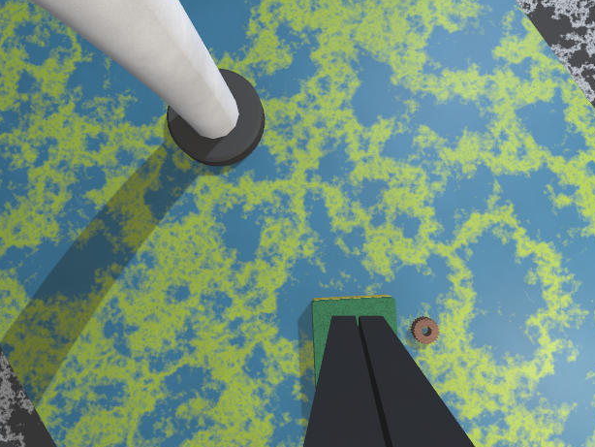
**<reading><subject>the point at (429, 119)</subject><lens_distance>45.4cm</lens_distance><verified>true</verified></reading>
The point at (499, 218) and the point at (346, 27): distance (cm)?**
About 29.5 centimetres.

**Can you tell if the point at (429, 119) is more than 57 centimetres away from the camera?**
No.

